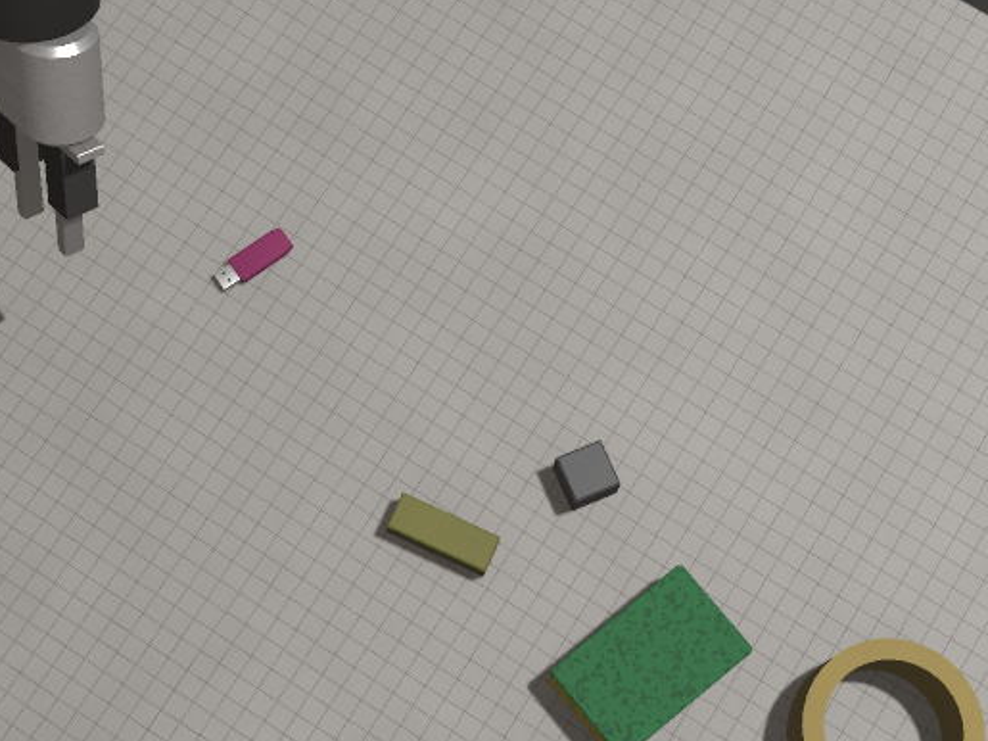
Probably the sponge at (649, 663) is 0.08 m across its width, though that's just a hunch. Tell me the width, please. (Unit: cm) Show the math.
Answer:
Distance from the camera: about 117.9 cm
Opposite edges: (612, 620), (685, 707)
Size in the image = sqrt((685 - 612)^2 + (707 - 620)^2) = 114 px
Focal length: about 2120 px
Real size = distance from the camera * size in the image / focal length = 117.9 * 114 / 2120 = 6.3 cm
